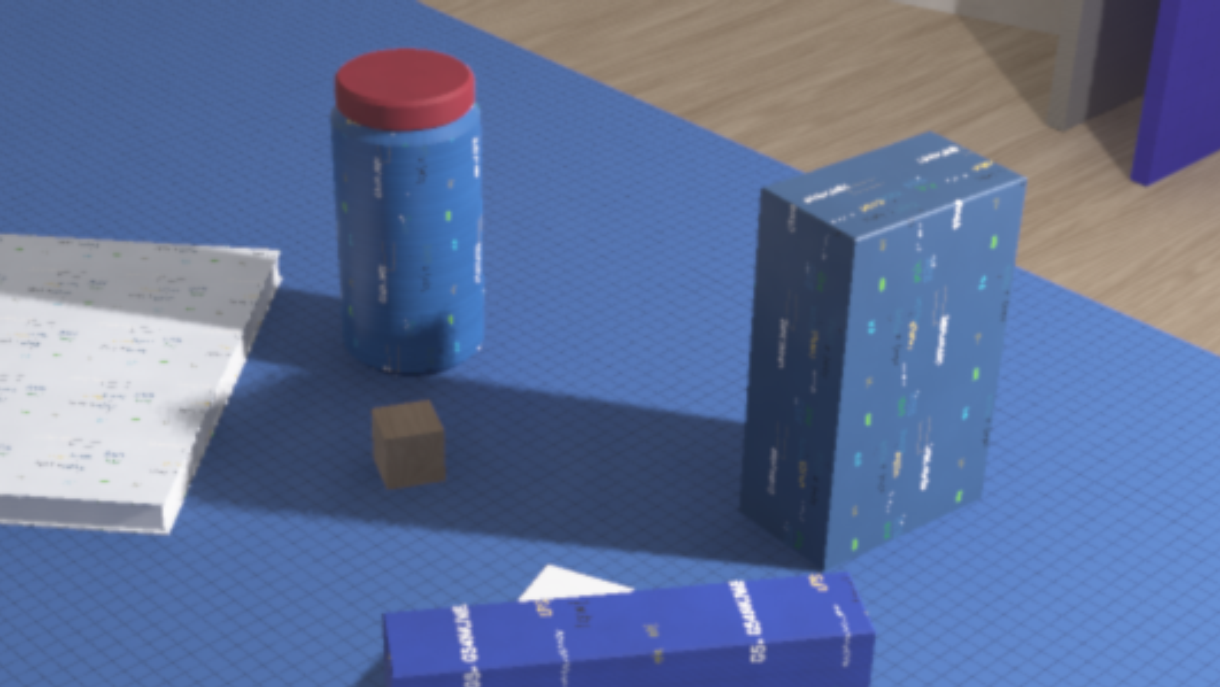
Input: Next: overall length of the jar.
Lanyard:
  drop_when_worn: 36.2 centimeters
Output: Approximately 15.5 centimeters
